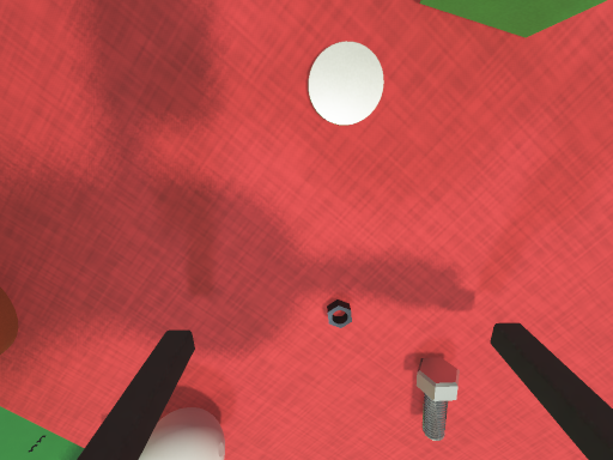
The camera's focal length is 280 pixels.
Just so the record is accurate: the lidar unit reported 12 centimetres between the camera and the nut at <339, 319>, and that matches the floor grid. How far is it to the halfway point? 6 centimetres
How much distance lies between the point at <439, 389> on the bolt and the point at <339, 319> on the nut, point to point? 4.8 centimetres
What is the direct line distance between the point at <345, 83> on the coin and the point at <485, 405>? 15.8 centimetres
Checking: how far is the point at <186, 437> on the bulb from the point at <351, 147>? 13.2 centimetres
